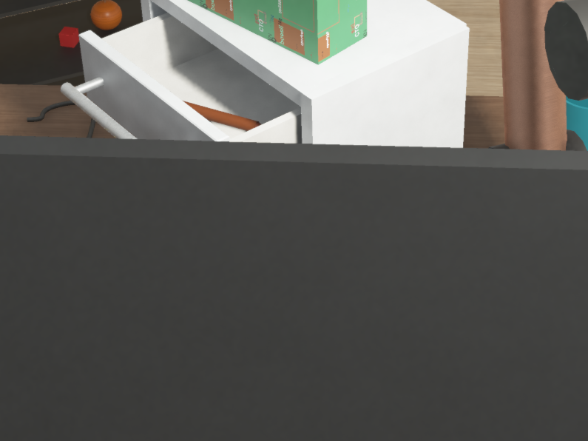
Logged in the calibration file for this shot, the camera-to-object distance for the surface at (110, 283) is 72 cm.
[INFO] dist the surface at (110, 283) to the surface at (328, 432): 14.4 cm
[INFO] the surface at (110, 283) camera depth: 72 cm
